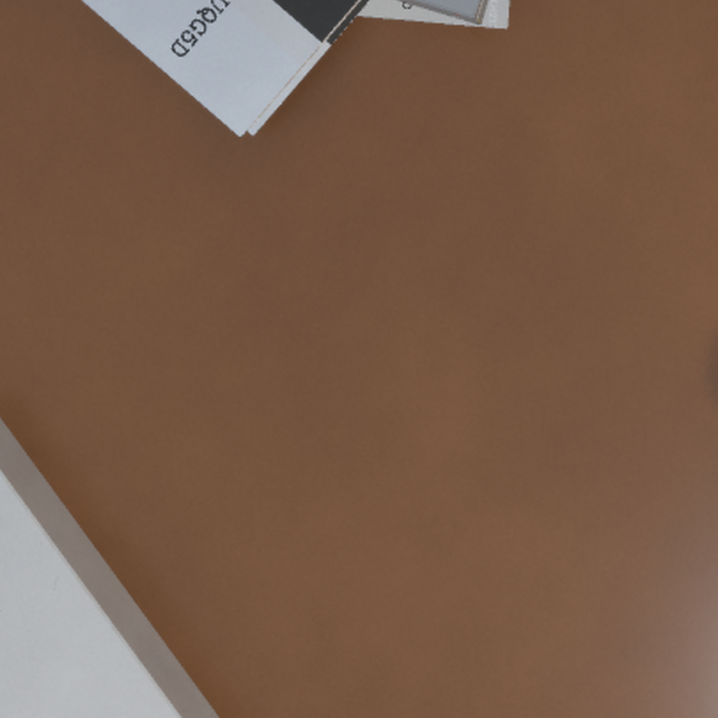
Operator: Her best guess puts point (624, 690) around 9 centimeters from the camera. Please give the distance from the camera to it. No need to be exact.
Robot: 74 centimeters
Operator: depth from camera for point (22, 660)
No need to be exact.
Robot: 72 centimeters
